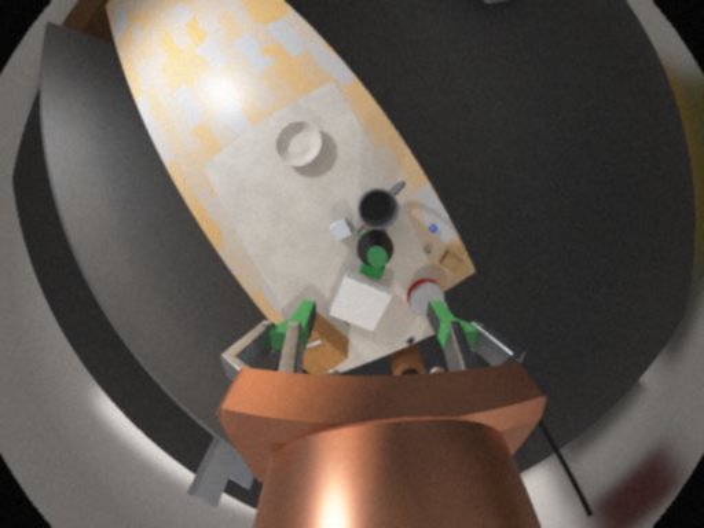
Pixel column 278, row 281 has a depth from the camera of 22.4 inches.
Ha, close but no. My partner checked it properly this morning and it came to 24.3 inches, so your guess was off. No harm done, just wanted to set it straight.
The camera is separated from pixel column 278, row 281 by 24.3 inches.
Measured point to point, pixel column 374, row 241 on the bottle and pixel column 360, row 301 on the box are 7.8 inches apart.
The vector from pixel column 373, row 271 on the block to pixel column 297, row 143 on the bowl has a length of 13.6 inches.
